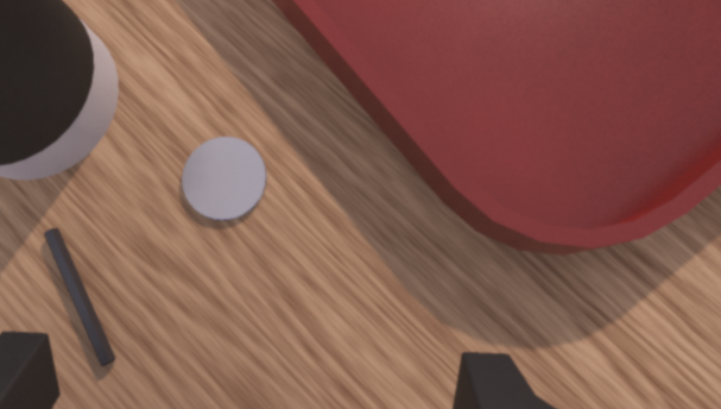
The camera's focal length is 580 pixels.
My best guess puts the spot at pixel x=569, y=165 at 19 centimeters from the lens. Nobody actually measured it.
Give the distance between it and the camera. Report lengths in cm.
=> about 14.4 centimeters
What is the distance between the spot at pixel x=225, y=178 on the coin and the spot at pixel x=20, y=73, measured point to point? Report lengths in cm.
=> about 5.2 centimeters
